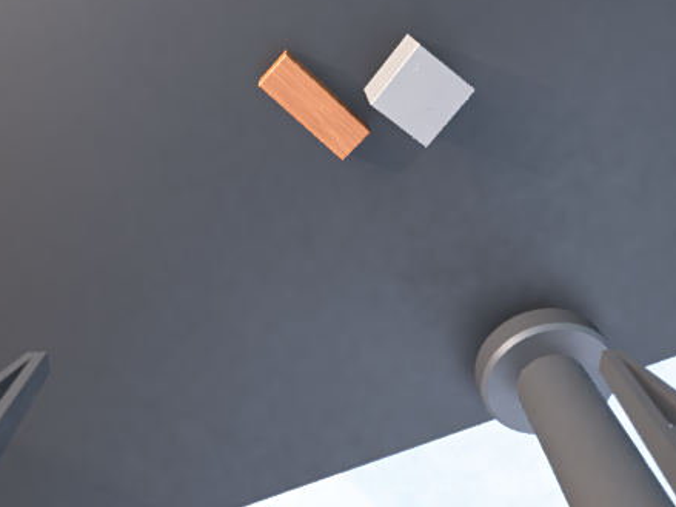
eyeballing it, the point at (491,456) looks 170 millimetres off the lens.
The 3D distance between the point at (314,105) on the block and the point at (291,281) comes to 119 millimetres.
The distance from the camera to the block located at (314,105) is 337 millimetres.
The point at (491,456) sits 1447 millimetres from the camera.
